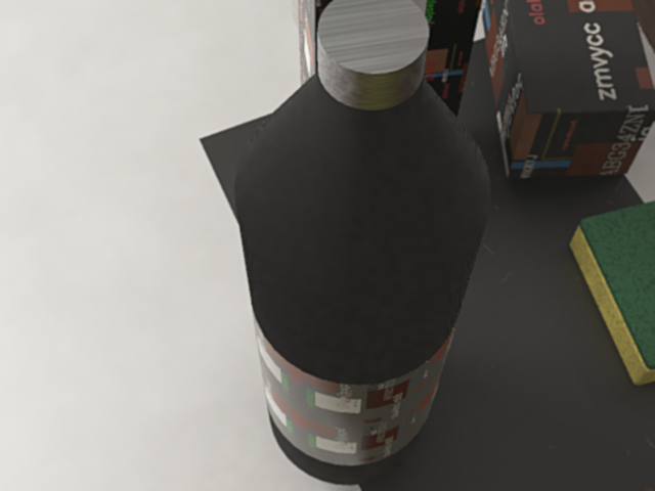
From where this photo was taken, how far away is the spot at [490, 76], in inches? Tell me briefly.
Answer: 25.2 in or so.
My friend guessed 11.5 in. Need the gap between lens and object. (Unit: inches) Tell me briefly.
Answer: About 25.2 in from the camera.
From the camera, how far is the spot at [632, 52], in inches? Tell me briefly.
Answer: It's roughly 22.2 in from the lens.
